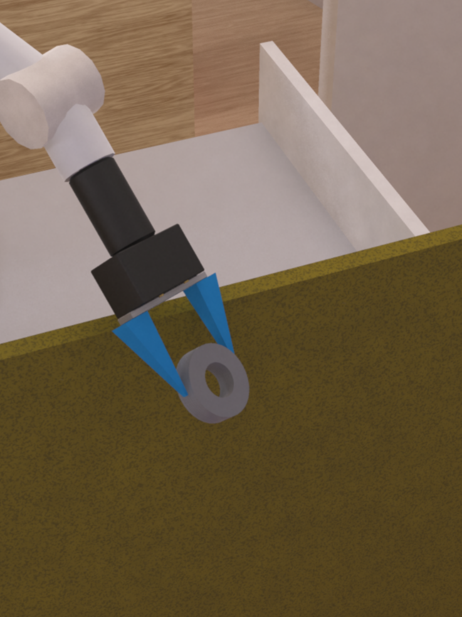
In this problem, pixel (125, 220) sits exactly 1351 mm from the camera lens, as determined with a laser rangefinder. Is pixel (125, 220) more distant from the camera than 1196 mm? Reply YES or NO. YES
